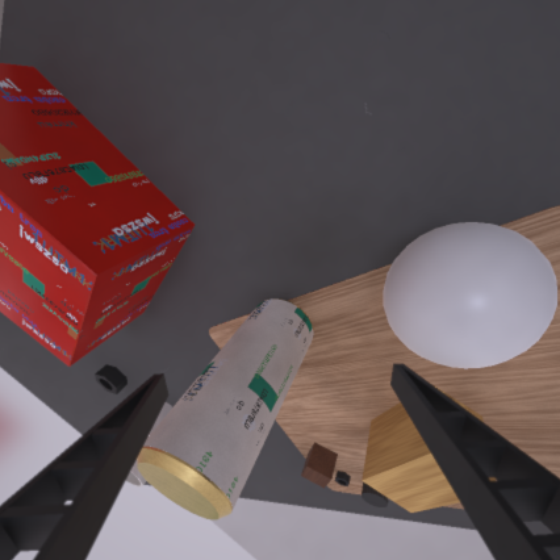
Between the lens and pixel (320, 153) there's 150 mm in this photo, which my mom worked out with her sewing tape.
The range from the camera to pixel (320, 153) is 150 mm.
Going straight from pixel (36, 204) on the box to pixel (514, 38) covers 214 mm.
